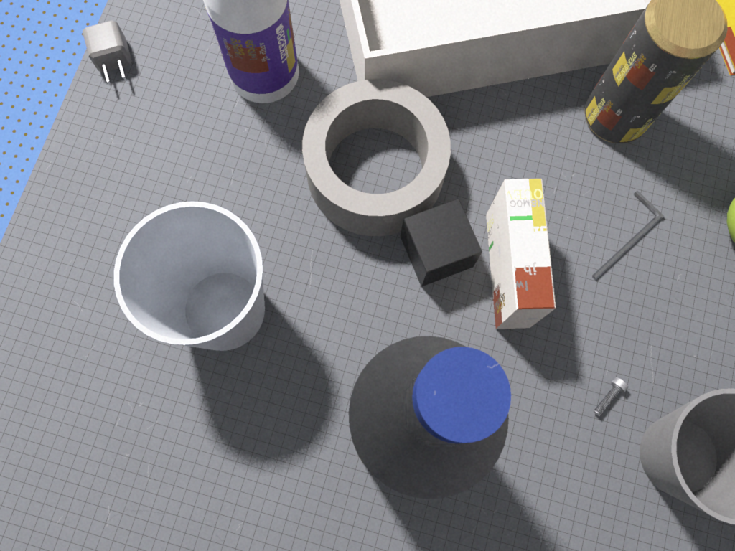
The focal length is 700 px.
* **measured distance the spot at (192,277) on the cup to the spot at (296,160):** 12.7cm
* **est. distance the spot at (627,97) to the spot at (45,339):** 46.4cm
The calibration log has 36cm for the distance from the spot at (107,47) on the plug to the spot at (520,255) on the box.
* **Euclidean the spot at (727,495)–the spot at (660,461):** 6cm
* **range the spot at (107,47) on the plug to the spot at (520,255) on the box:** 36cm
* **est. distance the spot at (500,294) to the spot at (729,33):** 30.9cm
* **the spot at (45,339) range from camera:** 52.6cm
